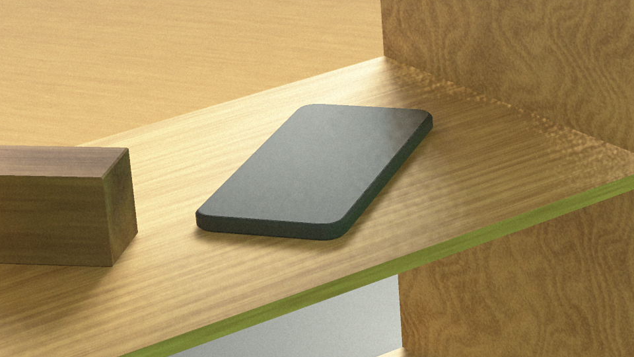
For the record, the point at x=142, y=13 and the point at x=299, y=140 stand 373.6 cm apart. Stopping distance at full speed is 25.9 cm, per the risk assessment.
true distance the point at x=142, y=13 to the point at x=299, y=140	373.6 cm.
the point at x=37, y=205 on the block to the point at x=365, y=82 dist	26.6 cm.
